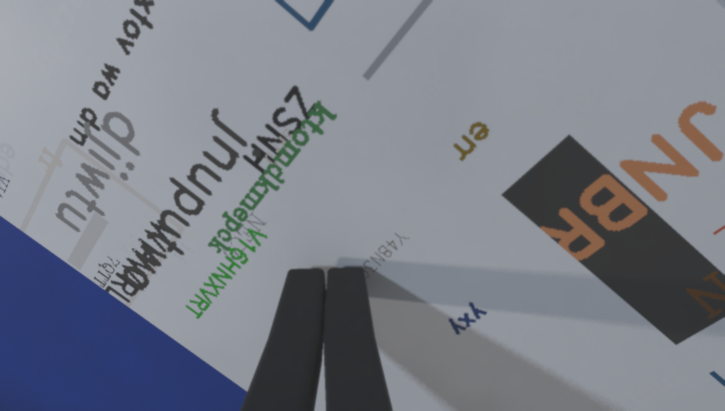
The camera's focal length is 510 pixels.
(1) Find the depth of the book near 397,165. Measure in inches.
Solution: 4.5
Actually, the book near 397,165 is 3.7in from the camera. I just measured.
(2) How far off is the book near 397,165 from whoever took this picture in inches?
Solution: 3.7
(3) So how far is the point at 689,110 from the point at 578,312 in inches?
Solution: 1.7
